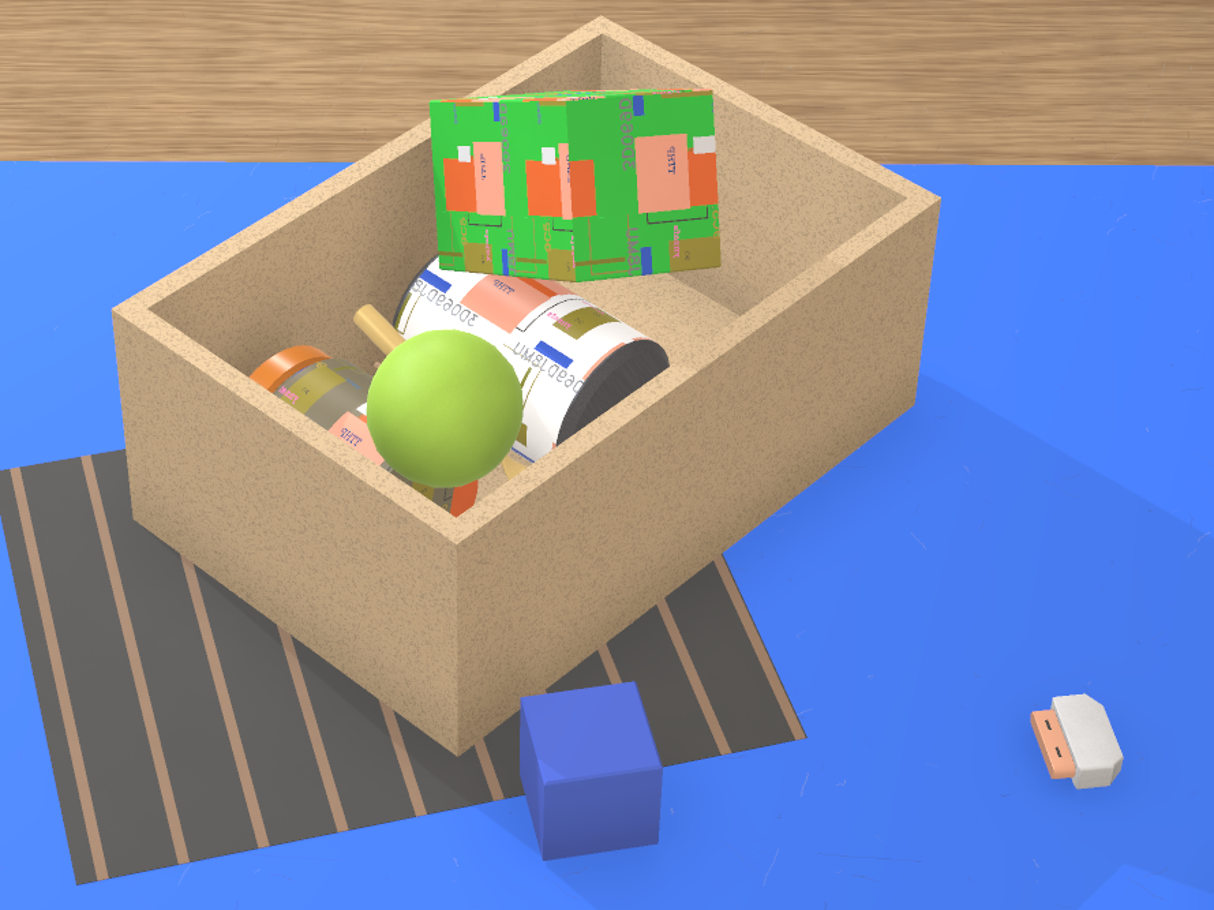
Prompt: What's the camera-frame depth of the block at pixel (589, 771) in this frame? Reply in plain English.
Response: The camera sees the block at pixel (589, 771) at a depth of 1144 millimeters.

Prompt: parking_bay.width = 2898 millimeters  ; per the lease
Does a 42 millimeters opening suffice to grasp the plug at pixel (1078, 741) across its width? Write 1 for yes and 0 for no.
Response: 1

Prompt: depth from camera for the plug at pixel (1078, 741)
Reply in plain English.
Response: The plug at pixel (1078, 741) is at a depth of 1204 millimeters.

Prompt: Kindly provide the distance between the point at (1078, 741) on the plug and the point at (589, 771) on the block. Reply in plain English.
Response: The distance from the point at (1078, 741) on the plug to the point at (589, 771) on the block is 207 millimeters.

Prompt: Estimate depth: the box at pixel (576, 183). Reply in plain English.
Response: The range from the camera to the box at pixel (576, 183) is 1219 millimeters.

